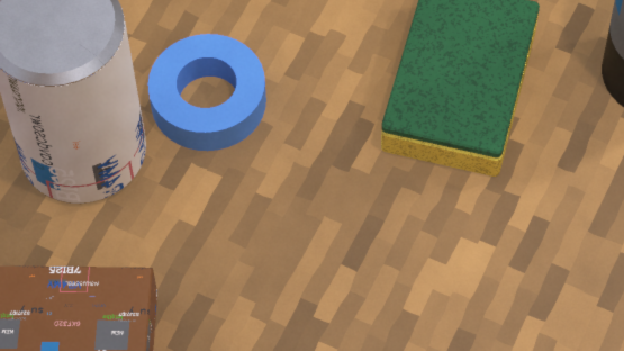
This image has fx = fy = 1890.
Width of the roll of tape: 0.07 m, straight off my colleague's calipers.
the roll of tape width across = 0.07 m
